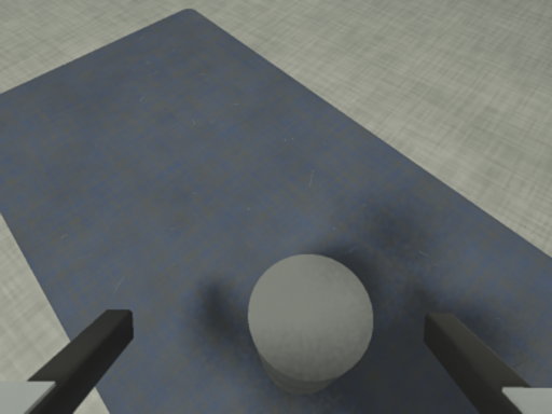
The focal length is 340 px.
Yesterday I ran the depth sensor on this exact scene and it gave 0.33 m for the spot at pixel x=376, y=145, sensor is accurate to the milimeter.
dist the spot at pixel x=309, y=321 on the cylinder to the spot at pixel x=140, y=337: 0.147 m
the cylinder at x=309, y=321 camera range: 0.153 m
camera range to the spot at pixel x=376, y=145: 0.33 m
